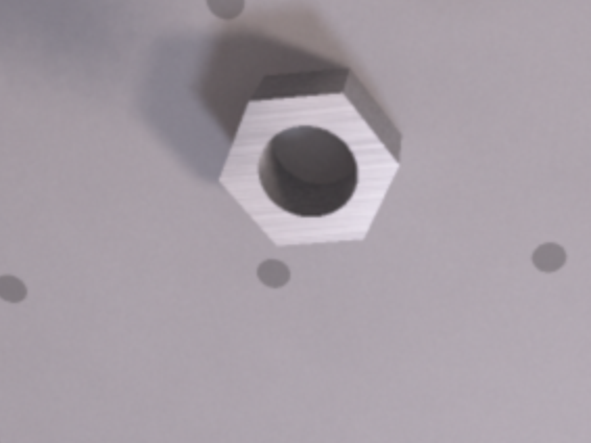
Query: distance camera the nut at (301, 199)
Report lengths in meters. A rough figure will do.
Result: 0.15 m.
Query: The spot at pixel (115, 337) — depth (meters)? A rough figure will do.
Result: 0.18 m.
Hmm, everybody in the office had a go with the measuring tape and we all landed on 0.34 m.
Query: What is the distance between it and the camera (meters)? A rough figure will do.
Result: 0.34 m.
